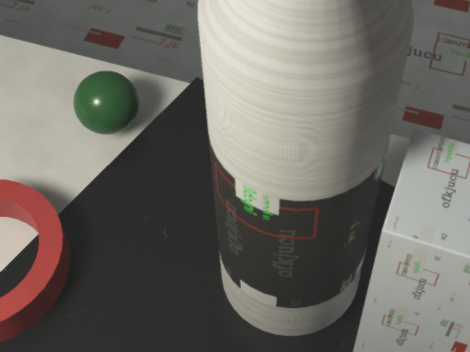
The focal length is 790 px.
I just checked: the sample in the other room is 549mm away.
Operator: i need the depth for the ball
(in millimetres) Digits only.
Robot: 536
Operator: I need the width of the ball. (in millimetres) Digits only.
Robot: 43
